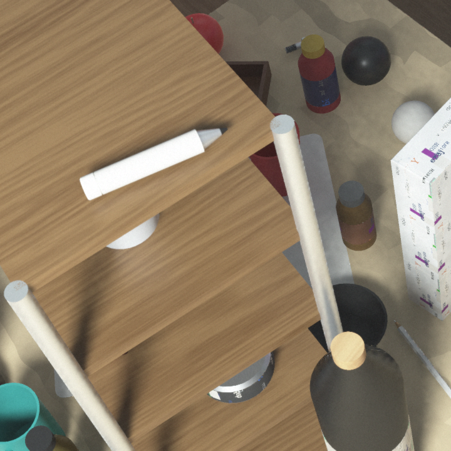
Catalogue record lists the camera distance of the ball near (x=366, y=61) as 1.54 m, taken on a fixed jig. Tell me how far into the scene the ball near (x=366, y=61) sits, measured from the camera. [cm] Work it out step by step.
Distance from the camera: about 154.0 cm, as given
Answer: 154.0 cm
